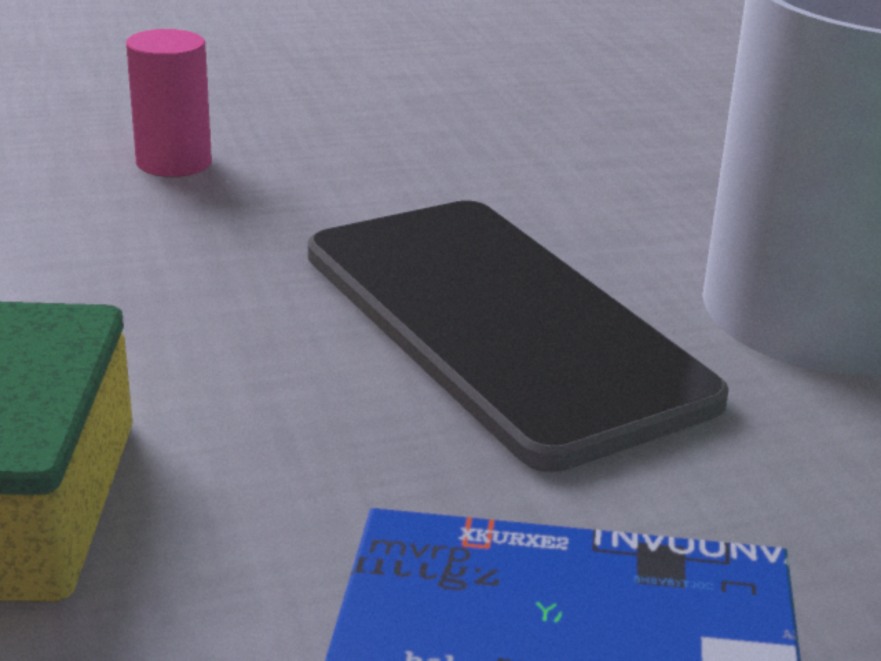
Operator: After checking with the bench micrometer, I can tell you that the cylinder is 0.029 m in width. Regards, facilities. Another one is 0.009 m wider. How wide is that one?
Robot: 0.038 m
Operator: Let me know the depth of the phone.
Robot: 0.45 m
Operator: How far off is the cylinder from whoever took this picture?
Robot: 0.536 m
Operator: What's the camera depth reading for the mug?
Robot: 0.428 m
